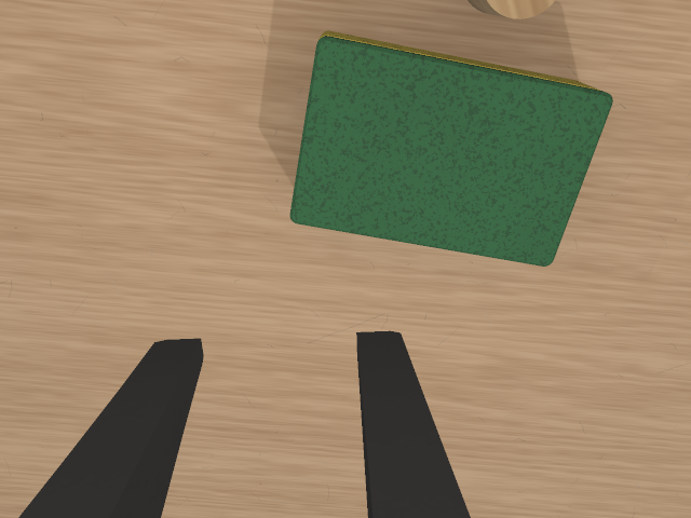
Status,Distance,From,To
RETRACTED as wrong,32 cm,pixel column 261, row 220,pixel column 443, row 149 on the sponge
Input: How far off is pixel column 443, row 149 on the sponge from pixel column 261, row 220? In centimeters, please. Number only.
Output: 8
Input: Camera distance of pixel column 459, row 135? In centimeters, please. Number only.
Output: 18.8
